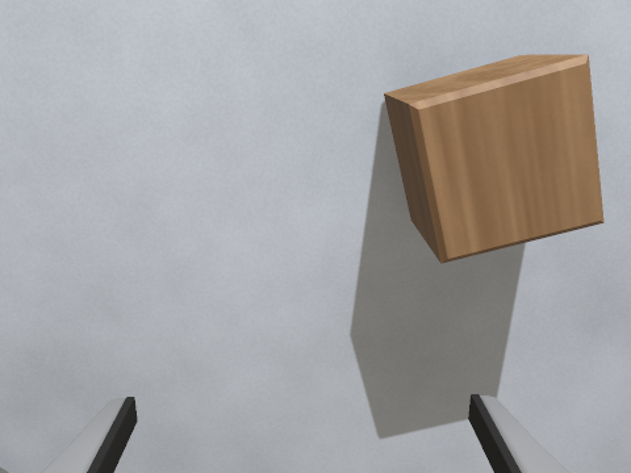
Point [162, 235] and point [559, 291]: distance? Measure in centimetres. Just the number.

11.7

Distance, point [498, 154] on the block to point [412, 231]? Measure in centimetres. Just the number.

4.6

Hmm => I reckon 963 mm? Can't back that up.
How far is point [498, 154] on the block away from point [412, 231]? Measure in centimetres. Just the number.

4.6

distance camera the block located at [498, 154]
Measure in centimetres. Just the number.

10.8

